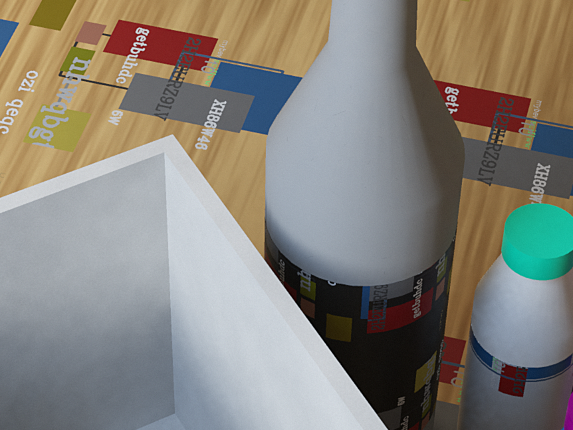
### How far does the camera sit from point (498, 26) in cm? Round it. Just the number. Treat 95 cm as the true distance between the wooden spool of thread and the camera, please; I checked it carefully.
108

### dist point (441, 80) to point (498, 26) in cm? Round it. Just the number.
6

